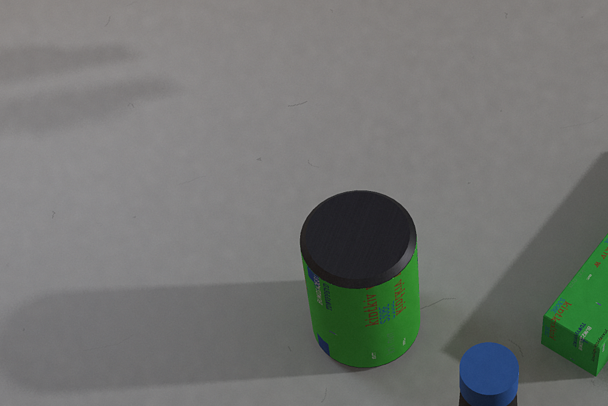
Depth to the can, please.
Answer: 94.9 cm
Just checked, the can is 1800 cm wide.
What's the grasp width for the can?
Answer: I think there's been a mix-up: it looks like 7.2 cm, not 1800 cm.
